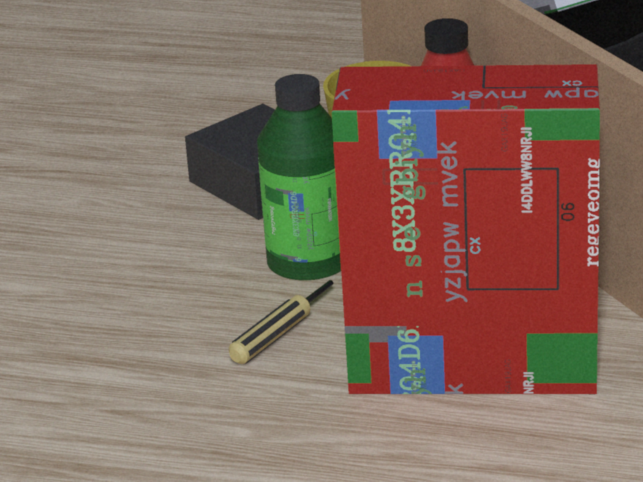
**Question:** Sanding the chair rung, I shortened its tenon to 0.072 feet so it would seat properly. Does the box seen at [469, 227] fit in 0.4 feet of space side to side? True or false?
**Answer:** False

